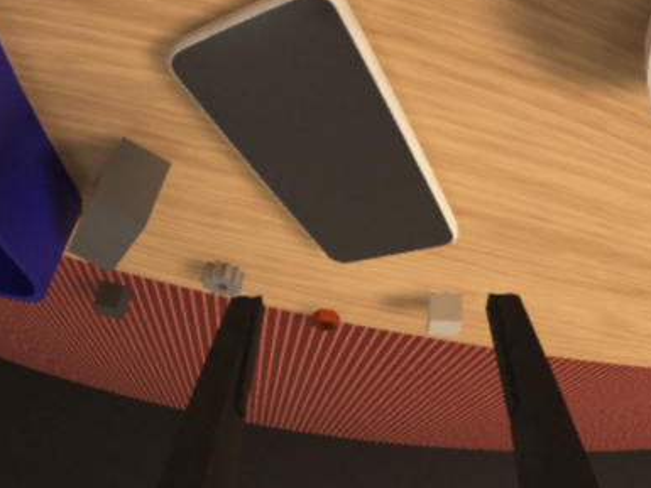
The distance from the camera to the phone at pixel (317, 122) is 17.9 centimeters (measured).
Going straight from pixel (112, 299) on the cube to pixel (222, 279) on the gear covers 10.1 centimeters.
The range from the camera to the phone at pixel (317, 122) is 17.9 centimeters.
